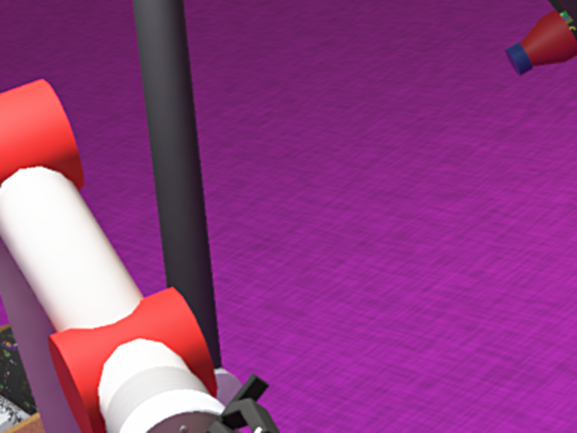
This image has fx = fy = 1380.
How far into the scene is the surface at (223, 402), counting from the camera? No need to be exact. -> about 120cm
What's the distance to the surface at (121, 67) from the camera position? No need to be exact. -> about 273cm
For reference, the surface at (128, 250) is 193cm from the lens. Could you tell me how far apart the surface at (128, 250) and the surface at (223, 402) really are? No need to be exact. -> about 76cm
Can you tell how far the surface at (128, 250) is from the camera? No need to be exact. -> 193cm
